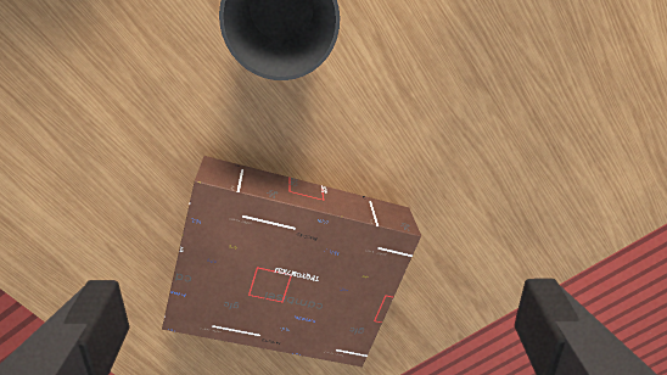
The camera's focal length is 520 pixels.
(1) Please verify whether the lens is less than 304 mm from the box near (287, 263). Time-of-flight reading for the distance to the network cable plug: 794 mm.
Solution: no
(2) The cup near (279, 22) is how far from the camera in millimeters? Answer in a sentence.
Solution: The depth at the cup near (279, 22) is 438 mm.
